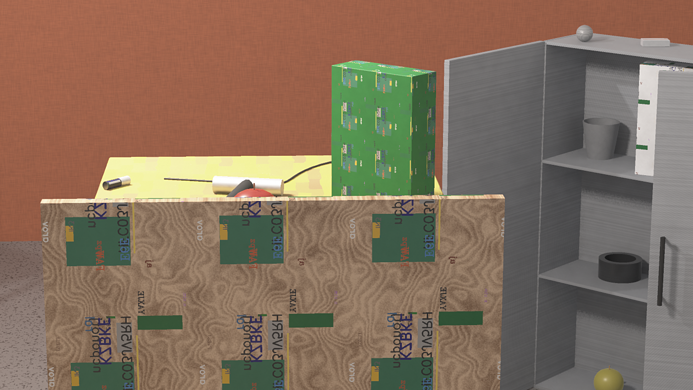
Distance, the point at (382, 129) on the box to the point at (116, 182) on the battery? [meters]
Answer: around 0.45 m
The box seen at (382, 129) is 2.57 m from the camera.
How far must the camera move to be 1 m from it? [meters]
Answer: 1.57 m
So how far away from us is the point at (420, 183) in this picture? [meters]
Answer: around 2.57 m
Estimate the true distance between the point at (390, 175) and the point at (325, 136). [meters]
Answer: around 2.93 m
